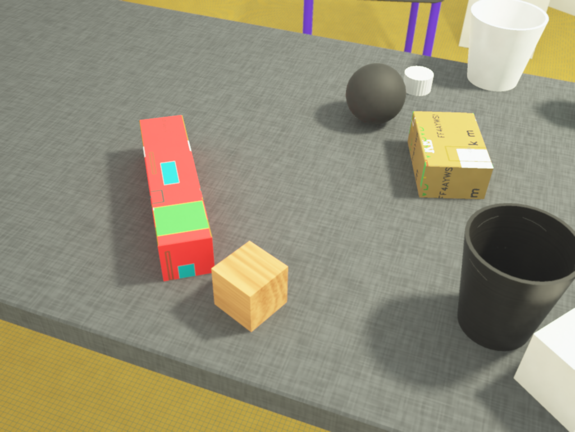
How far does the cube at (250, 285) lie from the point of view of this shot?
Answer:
46.7 centimetres.
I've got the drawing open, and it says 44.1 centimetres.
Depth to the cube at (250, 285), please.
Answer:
44.1 centimetres.
